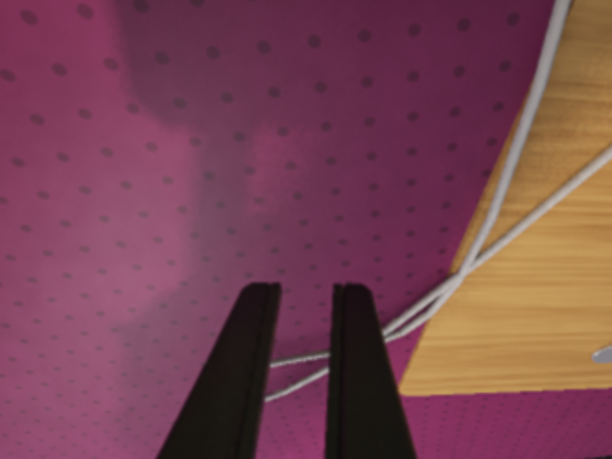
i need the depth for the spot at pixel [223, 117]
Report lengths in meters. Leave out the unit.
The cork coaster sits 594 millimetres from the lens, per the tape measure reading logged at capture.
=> 0.127
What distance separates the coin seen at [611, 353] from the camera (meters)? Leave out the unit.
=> 0.238
